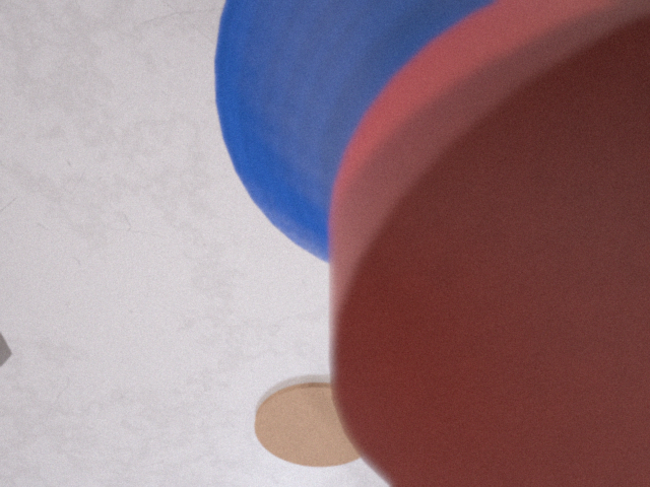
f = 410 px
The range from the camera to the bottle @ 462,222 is 14 mm.
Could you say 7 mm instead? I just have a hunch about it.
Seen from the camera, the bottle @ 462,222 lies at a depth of 14 mm.
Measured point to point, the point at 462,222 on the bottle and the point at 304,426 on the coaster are 294 mm apart.
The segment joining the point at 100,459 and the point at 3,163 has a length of 235 mm.
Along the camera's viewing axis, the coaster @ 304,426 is 279 mm out.
